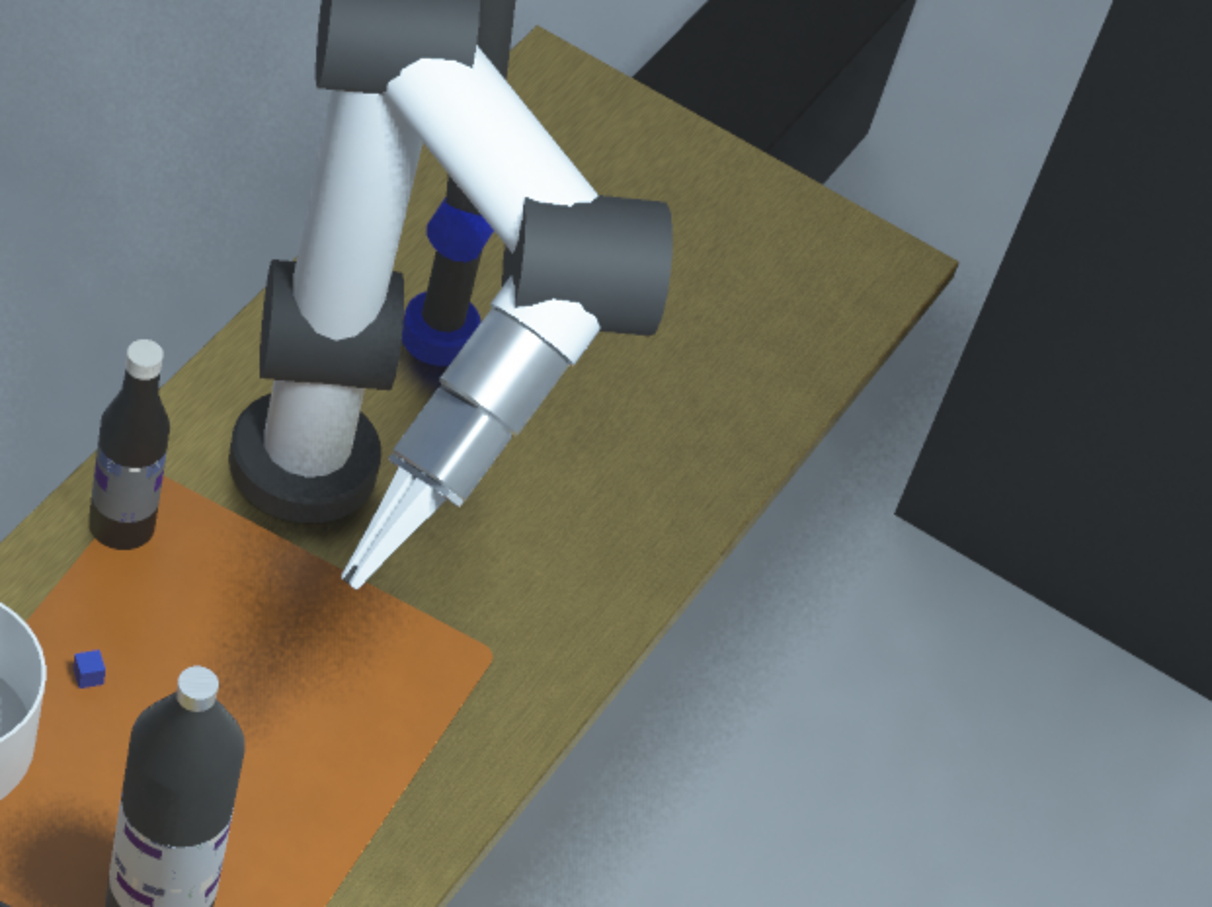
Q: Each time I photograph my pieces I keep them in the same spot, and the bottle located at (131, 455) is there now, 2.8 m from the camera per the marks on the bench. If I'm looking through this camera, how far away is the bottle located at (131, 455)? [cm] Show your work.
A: Depth ≈ 280.0 cm (given)
There's nothing to calculate: the depth is 280.0 cm.
